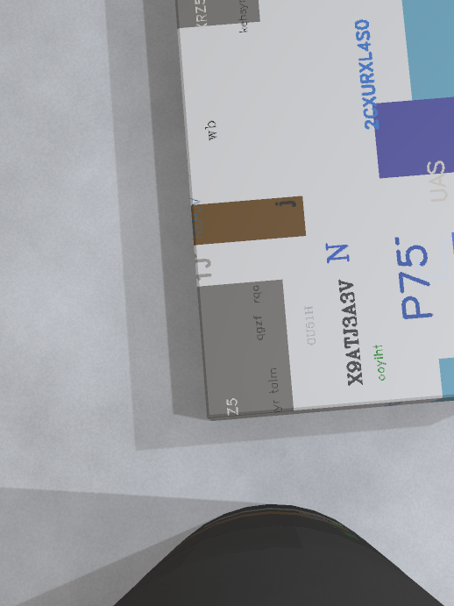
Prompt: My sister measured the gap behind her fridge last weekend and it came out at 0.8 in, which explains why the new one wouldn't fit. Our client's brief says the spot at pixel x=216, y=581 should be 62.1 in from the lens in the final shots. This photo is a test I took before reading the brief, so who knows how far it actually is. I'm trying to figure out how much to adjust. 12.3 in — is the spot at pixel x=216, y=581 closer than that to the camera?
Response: Yep

